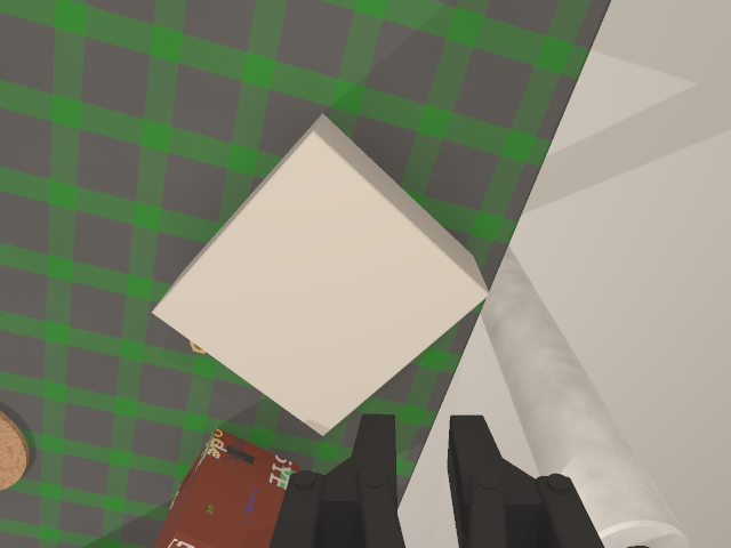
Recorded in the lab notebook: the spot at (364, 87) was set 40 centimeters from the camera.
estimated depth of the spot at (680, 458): 198 centimeters.
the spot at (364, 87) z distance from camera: 40 centimeters.
